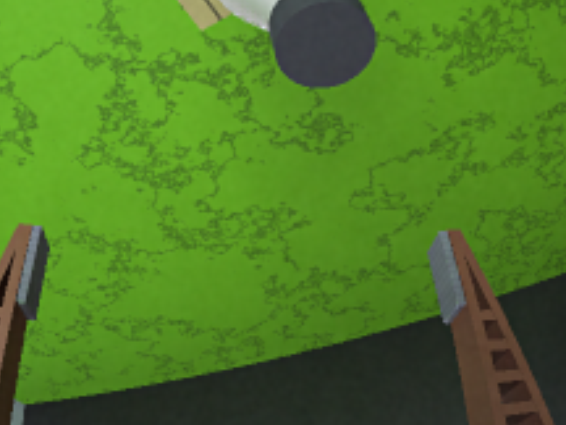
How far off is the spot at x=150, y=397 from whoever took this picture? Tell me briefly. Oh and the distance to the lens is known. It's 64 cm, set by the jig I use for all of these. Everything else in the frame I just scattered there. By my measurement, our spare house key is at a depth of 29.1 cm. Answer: That's 64 cm.
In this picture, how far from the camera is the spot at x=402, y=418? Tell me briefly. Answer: That's 54.5 cm.
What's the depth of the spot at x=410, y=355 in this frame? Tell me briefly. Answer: The camera is 58.3 cm from the spot at x=410, y=355.
